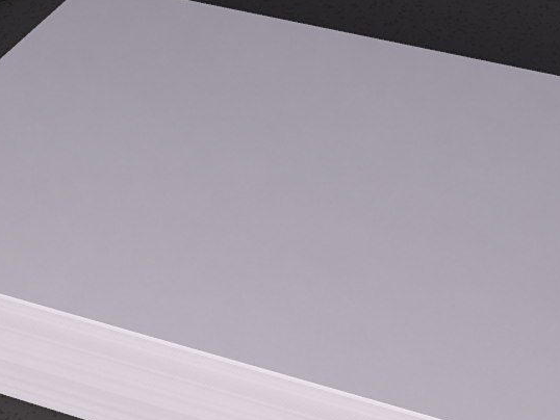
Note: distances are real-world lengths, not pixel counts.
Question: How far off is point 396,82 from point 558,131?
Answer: about 61 mm

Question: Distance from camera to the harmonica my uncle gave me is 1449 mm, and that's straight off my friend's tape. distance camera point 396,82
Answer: about 577 mm

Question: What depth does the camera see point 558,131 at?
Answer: about 551 mm

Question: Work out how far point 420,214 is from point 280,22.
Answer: about 129 mm

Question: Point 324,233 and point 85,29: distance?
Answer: about 153 mm

